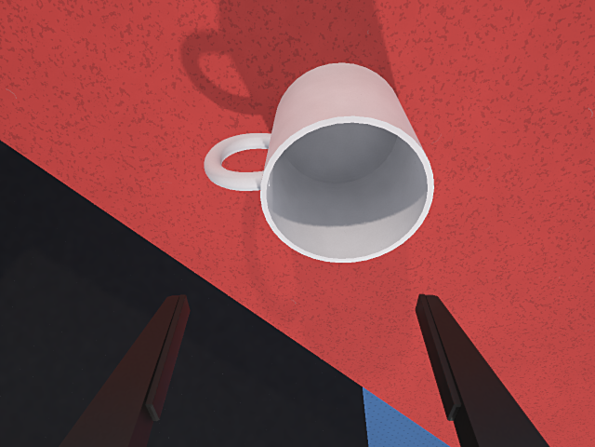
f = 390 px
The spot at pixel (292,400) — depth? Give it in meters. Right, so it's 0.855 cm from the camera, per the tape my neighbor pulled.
Roughly 0.855 meters. The 0.855 cm figure must have the wrong number or unit.
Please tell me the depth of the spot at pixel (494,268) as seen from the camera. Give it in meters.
0.339 meters.
